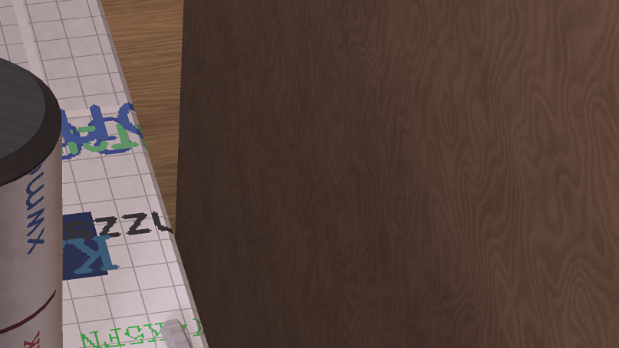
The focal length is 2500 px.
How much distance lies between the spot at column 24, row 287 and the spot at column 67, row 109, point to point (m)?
0.204 m
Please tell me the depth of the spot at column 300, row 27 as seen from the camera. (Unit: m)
1.235 m
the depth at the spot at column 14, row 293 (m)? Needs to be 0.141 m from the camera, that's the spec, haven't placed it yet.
0.622 m
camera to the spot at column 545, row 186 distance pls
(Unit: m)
0.895 m
